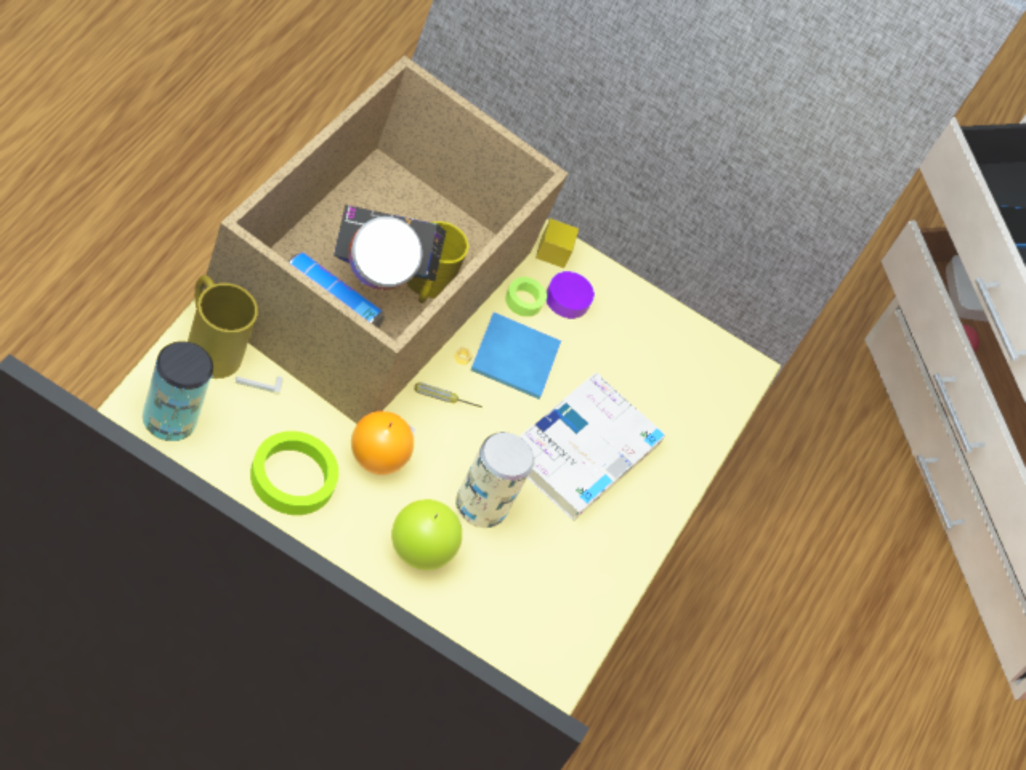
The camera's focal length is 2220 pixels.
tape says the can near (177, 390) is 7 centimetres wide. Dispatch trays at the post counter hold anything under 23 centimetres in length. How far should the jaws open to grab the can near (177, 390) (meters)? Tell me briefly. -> The physical width of the can near (177, 390) comes out to 0.07 m.
